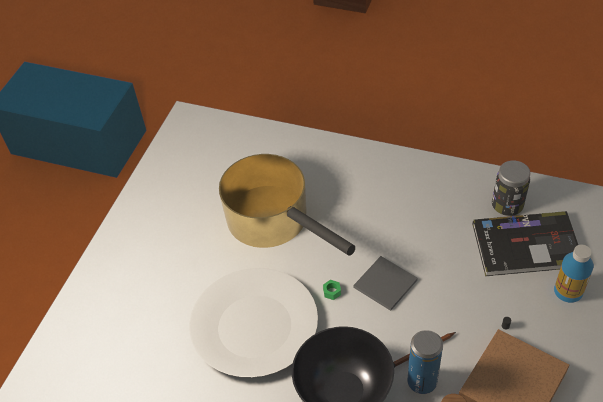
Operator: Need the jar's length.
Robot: 11cm
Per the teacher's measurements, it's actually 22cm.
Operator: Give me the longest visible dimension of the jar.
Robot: 22cm
